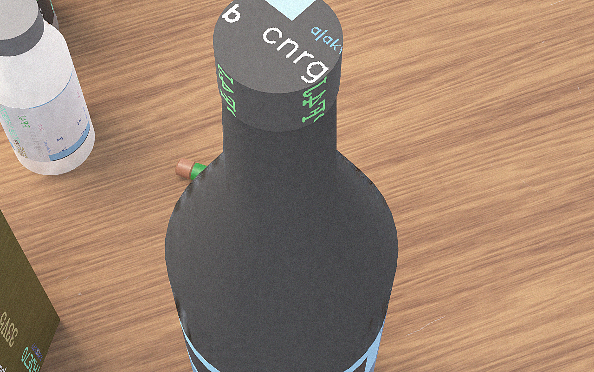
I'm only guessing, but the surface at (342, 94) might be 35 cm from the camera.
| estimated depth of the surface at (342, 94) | 59.5 cm |
